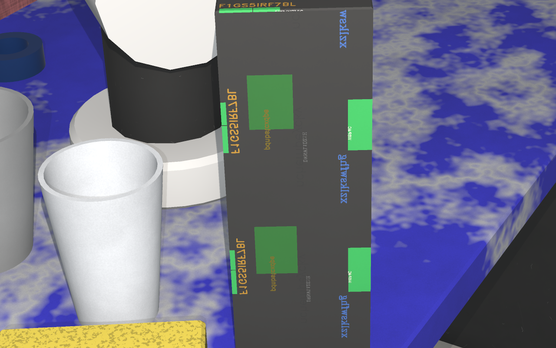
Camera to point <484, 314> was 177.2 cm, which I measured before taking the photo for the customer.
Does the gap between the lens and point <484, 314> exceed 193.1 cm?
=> no
